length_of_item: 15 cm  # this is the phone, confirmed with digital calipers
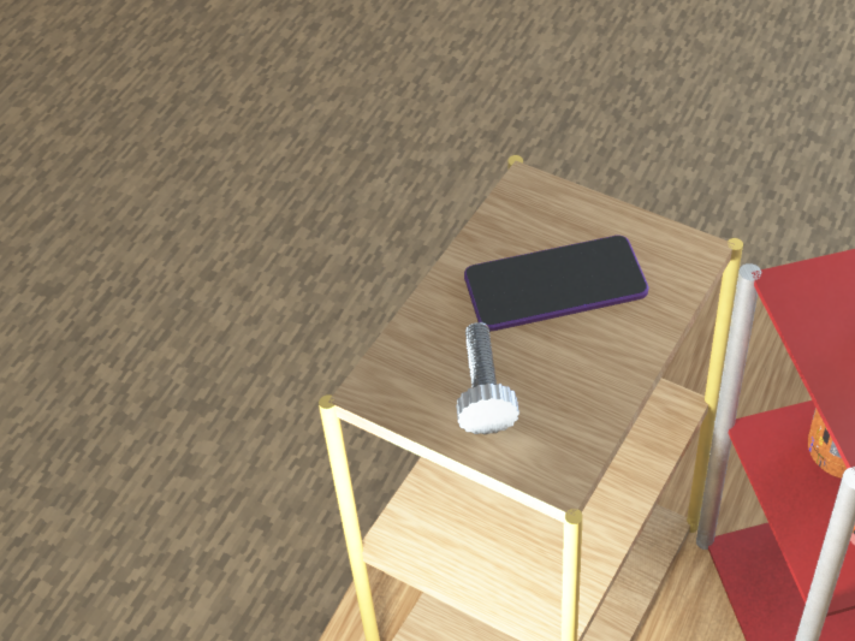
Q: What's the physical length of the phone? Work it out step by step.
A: Actual size = 15.0 cm (as stated)
No estimate is needed, so the answer is 15.0 cm.
